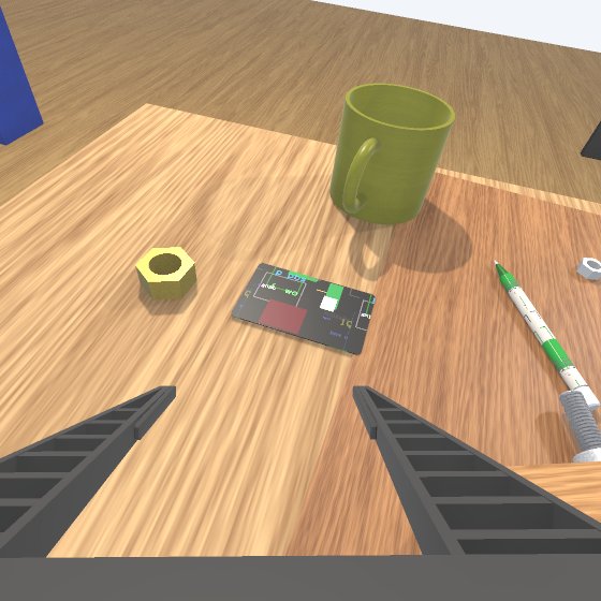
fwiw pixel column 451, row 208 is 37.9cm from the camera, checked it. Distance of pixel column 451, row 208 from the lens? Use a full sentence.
The camera sees pixel column 451, row 208 at a depth of 37.9cm.
